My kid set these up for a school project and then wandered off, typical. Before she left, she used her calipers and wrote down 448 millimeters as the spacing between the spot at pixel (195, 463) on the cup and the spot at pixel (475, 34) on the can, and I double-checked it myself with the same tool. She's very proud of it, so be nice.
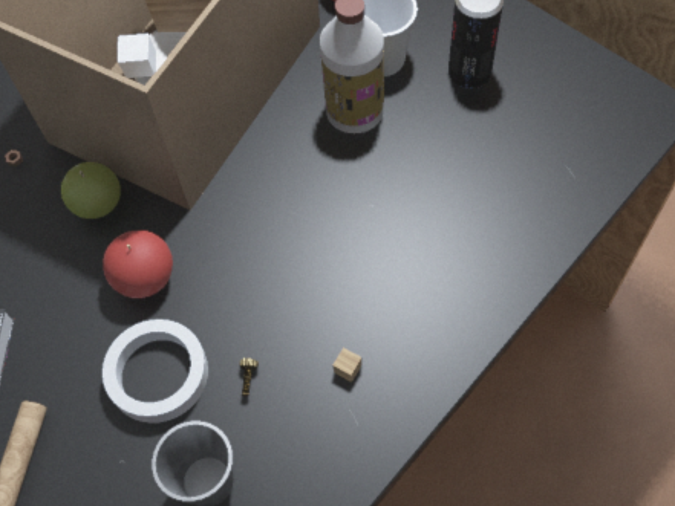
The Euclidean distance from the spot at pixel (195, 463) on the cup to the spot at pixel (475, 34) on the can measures 448 millimeters.
